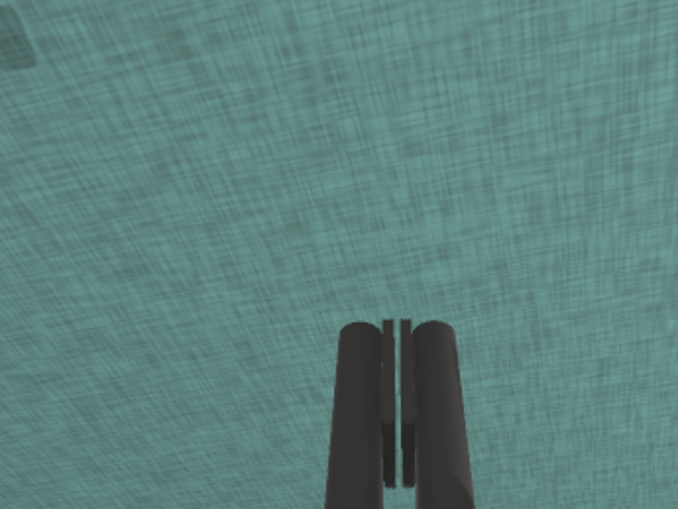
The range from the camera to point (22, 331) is 0.327 m.
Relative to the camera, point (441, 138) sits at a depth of 0.246 m.
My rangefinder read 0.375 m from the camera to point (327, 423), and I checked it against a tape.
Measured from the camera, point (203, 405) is 0.366 m away.
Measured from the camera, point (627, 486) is 0.415 m away.
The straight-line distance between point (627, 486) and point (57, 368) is 0.364 m.
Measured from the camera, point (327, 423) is 0.375 m away.
